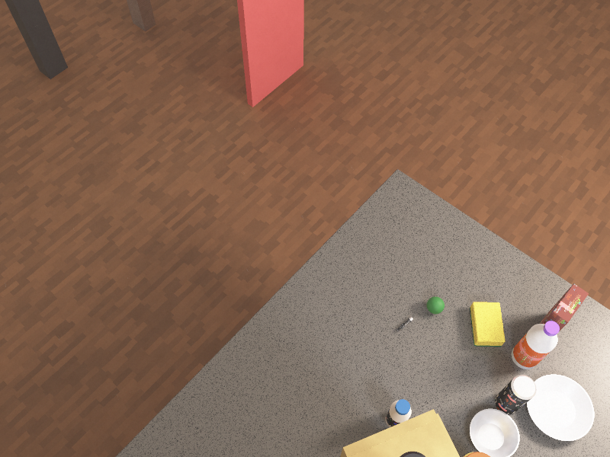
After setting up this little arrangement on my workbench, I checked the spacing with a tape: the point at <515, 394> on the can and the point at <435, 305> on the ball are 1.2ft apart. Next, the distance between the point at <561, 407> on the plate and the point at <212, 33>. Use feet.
around 9.6ft
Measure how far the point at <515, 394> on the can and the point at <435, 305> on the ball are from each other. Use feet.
1.2ft
